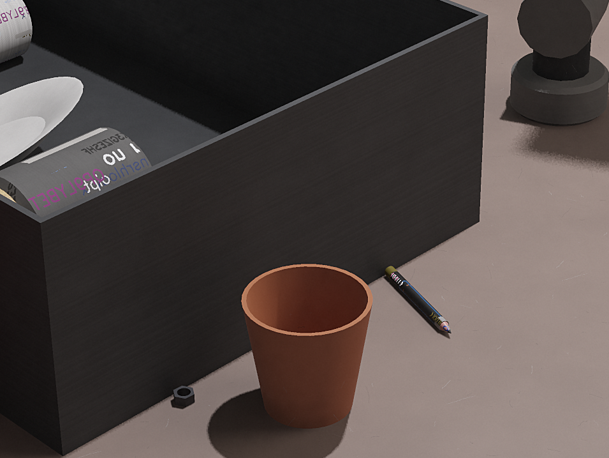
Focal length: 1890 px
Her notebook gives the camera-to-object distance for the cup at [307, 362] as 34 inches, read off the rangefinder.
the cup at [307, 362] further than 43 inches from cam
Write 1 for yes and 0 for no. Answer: 0
